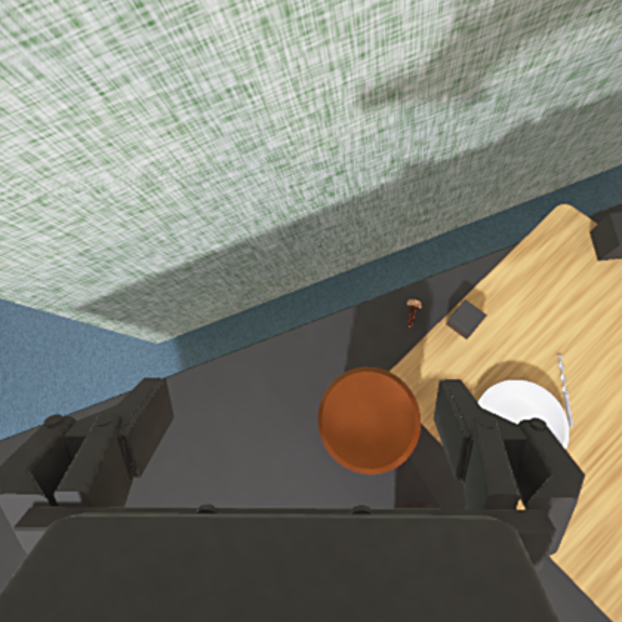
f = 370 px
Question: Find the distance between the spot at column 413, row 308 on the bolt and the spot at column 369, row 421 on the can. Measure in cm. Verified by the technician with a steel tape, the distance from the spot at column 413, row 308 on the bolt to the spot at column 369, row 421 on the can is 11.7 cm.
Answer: 11.7 cm

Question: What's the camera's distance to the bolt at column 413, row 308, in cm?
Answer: 28.4 cm

